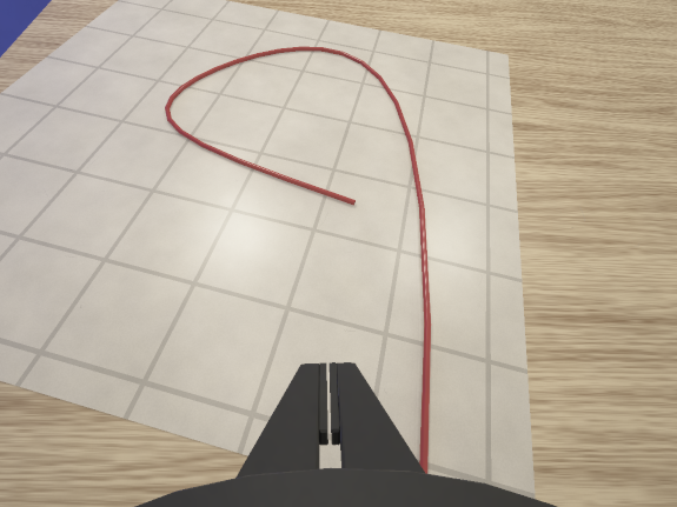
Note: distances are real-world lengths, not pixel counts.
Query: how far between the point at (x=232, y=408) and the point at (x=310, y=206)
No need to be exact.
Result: Approx. 0.14 metres.
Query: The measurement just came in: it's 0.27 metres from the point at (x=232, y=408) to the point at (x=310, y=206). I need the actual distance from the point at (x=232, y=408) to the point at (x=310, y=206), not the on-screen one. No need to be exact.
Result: 0.27 metres.
